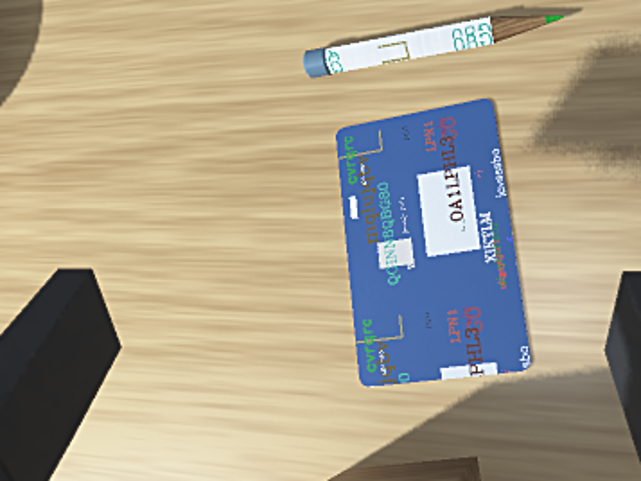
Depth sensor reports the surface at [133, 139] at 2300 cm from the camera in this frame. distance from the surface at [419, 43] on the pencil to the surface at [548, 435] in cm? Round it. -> 13 cm
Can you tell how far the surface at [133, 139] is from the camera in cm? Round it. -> I think there's been a mix-up: it looks like 25 cm, not 2300 cm.
